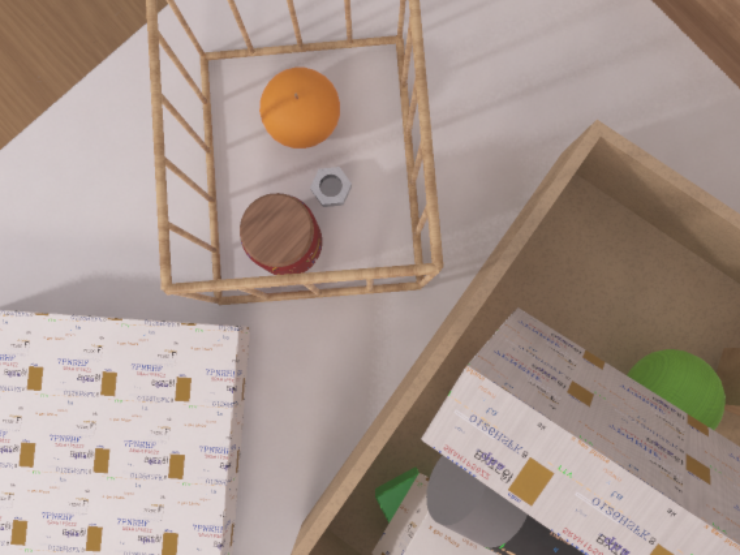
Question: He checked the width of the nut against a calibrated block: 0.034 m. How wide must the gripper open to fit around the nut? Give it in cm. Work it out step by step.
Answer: True size ≈ 3.4 cm (given)
No estimate is needed, so the answer is 3.4 cm.
